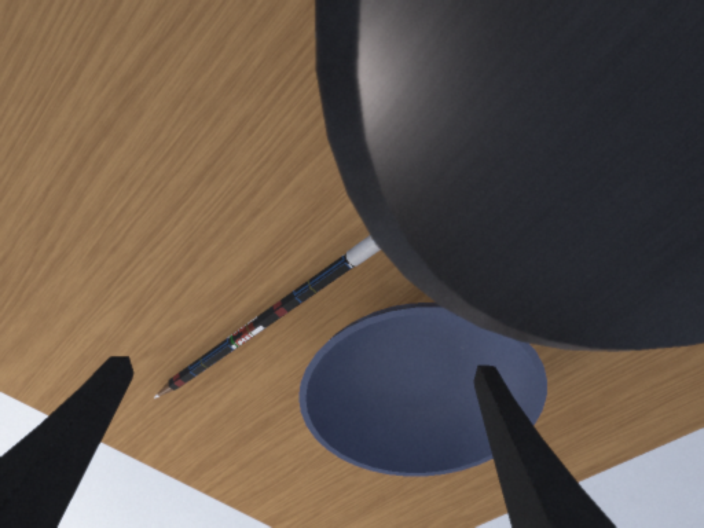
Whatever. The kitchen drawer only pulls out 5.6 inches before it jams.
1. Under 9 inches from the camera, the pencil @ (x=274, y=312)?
Yes.
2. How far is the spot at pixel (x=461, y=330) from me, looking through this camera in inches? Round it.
7
